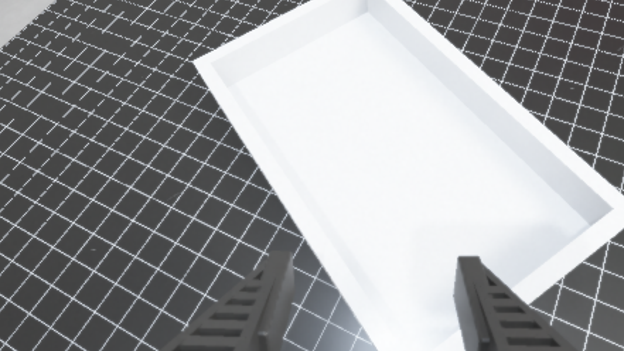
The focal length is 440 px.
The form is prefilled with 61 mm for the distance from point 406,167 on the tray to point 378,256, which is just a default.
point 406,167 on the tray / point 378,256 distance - 43 mm
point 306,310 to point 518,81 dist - 151 mm
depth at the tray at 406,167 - 197 mm
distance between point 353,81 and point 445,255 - 101 mm
